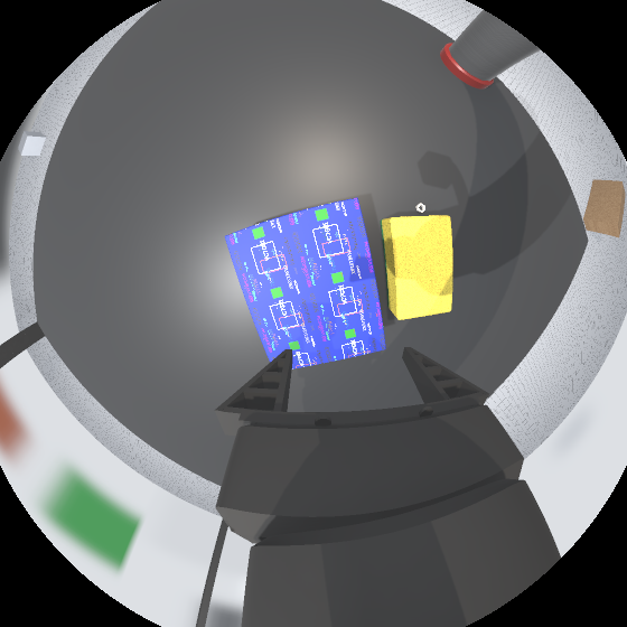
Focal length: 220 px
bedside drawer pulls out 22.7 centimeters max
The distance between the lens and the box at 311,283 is 19.8 centimeters.
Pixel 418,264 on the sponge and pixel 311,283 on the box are 10.8 centimeters apart.
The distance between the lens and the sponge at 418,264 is 19.6 centimeters.
